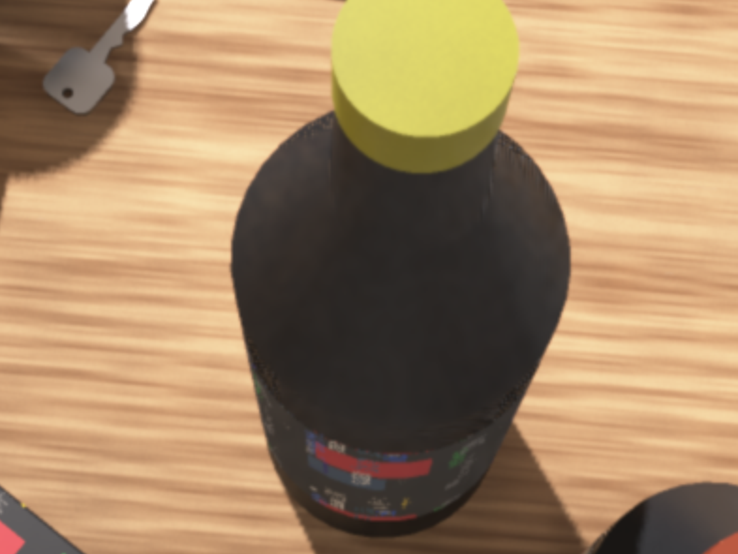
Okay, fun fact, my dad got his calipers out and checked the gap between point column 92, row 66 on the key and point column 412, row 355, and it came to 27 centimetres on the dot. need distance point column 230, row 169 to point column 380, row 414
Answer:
22.7 centimetres
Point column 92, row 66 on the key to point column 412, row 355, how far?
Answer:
27 centimetres
